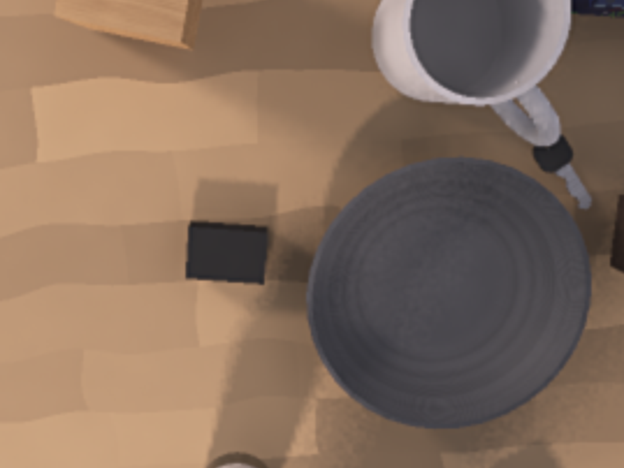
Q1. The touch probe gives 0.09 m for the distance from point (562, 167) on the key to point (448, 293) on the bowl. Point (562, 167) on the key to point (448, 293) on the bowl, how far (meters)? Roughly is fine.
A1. 0.09 m

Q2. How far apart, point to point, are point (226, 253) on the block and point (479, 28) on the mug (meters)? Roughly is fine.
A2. Approx. 0.18 m

